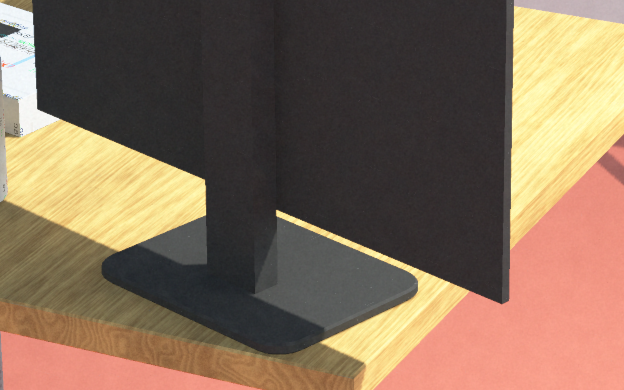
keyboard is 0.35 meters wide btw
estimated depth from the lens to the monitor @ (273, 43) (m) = 2.47
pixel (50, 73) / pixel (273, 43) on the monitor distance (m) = 0.29
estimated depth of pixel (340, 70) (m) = 2.43
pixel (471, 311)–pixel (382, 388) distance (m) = 0.25
